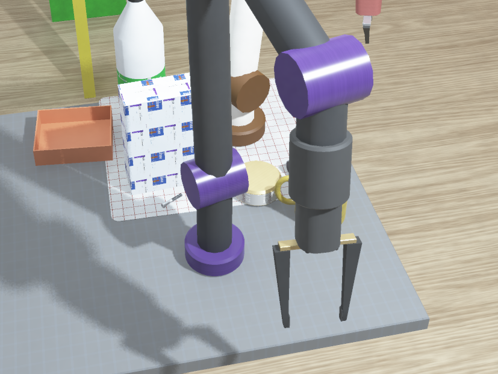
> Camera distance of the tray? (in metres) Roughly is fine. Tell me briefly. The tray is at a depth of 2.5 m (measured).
That's 2.5 m.
